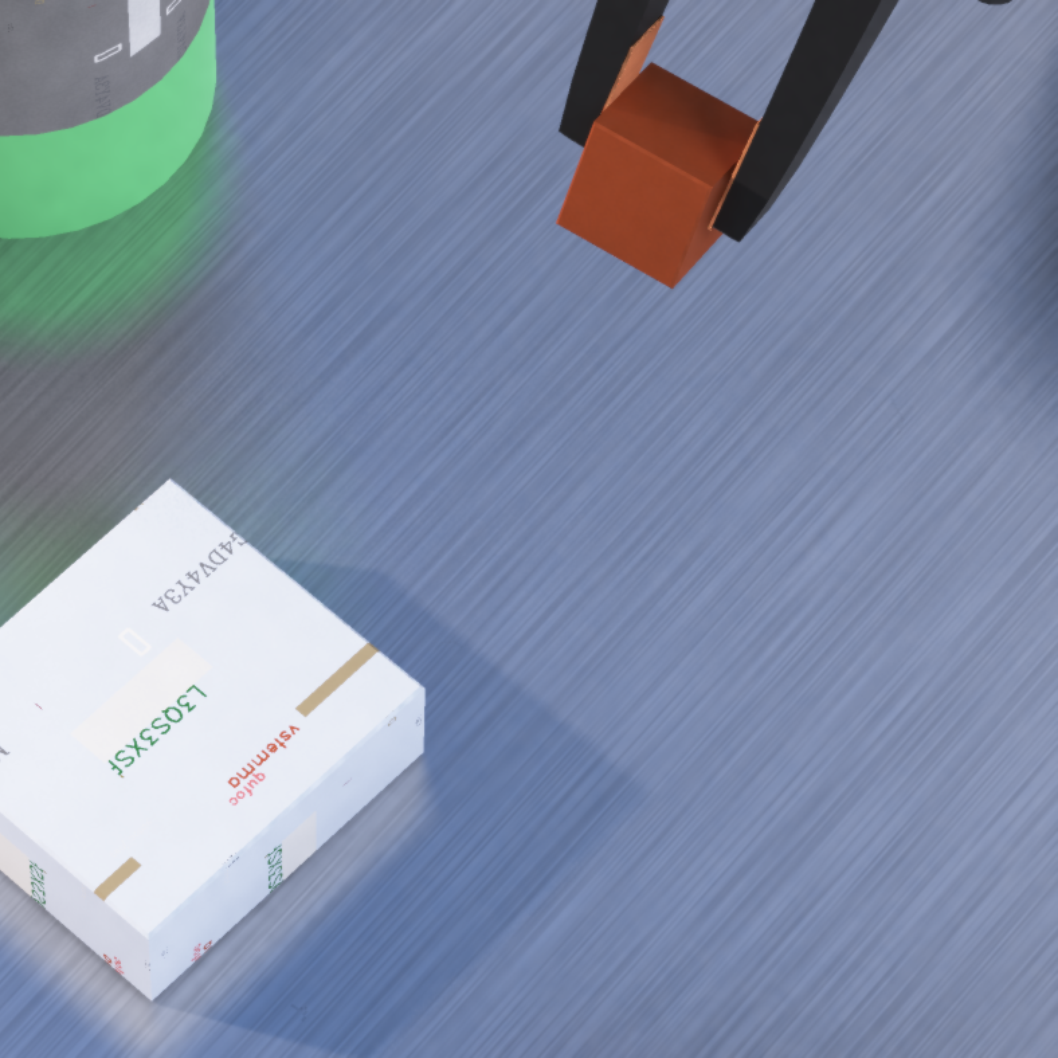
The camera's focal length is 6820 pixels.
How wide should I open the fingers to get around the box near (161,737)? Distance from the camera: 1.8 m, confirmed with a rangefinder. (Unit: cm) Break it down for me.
Depth = 180.0 cm (your figure)
Opposite edges: (8, 874), (312, 596)
Apparent span = √((312 - 8)² + (874 - 596)²) = 412 px
Actual span = depth · apparent span / focal length = 180.0 · 412 / 6820 = 10.9 cm
